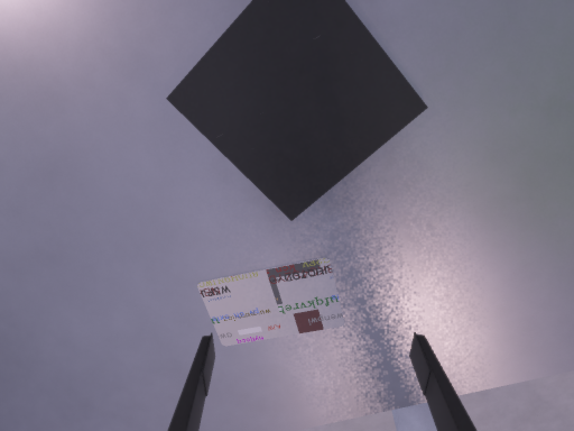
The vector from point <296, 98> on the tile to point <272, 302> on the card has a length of 0.129m.
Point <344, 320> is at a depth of 0.249m.
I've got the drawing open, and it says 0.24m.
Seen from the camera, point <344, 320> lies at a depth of 0.24m.
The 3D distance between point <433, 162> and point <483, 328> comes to 0.118m.
